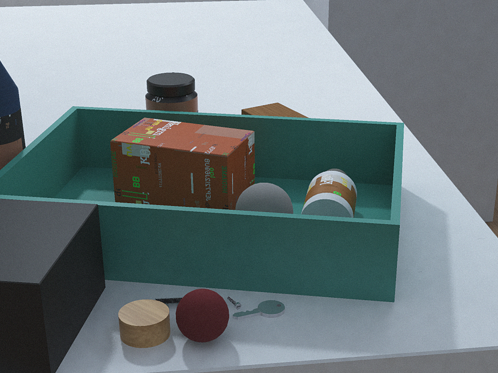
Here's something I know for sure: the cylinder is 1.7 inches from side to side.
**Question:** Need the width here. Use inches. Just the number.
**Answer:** 1.7

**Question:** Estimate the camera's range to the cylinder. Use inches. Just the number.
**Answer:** 29.3

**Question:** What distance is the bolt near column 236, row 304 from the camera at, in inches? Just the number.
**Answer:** 31.7

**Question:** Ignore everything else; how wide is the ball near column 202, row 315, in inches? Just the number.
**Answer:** 1.8

